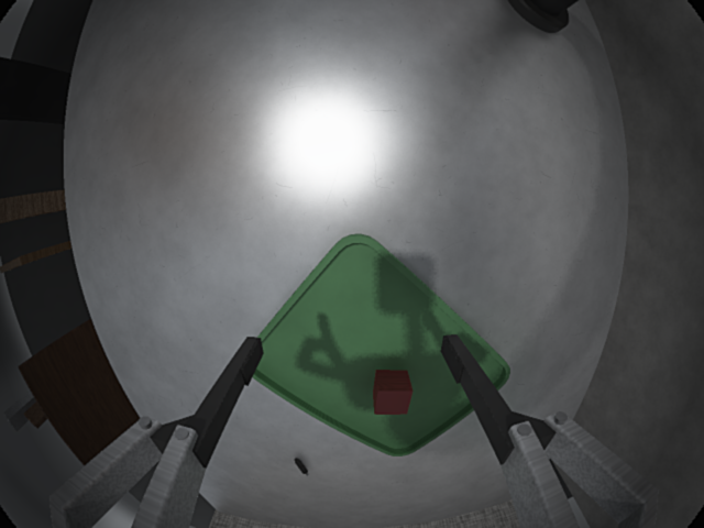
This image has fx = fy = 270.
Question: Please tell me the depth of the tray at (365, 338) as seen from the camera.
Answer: 0.259 metres

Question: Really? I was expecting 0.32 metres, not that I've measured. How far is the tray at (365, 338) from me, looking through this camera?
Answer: 0.259 metres

